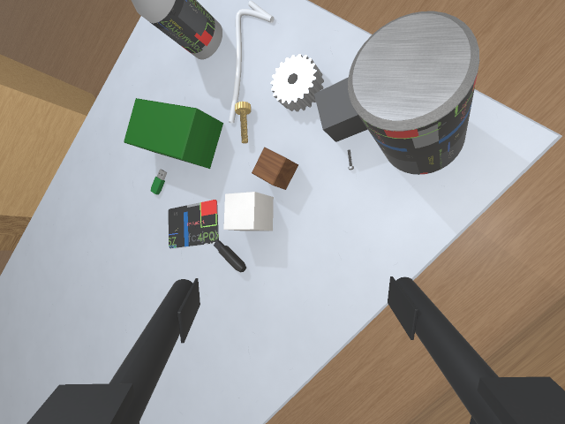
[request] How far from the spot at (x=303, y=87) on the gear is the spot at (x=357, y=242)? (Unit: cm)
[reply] The 3D distance between the spot at (x=303, y=87) on the gear and the spot at (x=357, y=242) comes to 16.5 centimetres.
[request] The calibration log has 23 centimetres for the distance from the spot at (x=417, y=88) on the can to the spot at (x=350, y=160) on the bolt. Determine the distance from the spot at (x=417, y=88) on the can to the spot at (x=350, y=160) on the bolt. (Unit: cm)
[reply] The vector from the spot at (x=417, y=88) on the can to the spot at (x=350, y=160) on the bolt has a length of 23 centimetres.
